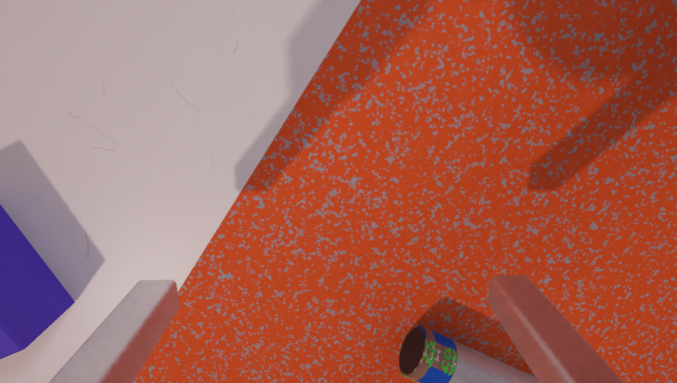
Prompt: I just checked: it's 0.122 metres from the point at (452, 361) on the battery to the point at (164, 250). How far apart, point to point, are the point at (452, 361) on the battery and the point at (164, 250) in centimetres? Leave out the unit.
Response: 12.2

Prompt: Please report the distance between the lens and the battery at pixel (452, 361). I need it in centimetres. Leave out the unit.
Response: 15.4

